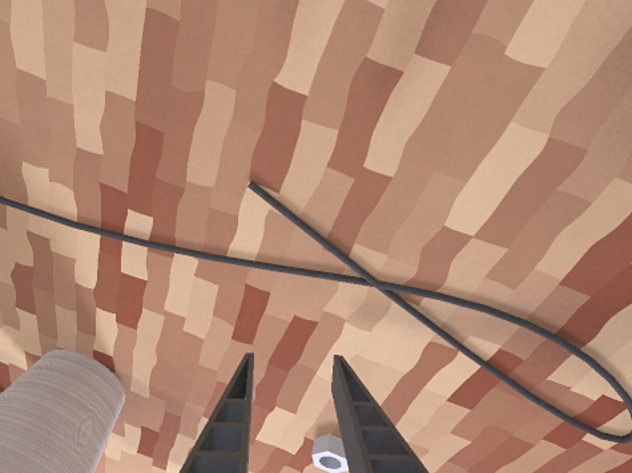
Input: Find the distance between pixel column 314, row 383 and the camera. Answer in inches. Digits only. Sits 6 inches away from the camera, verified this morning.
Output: 6
